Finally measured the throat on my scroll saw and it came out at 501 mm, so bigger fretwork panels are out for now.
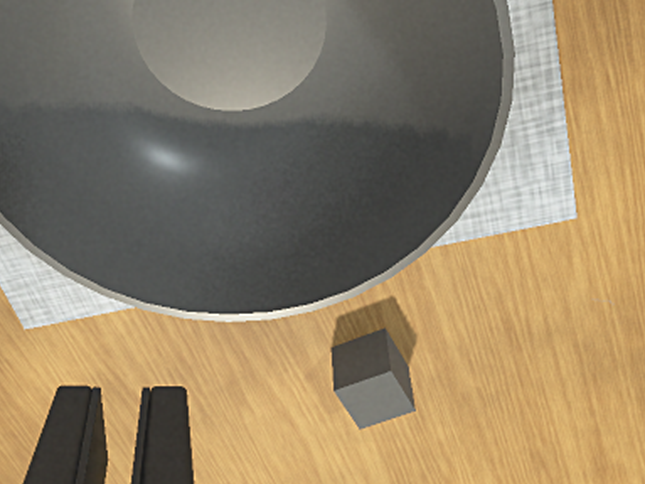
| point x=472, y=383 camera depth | 384 mm |
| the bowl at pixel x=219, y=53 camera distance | 283 mm |
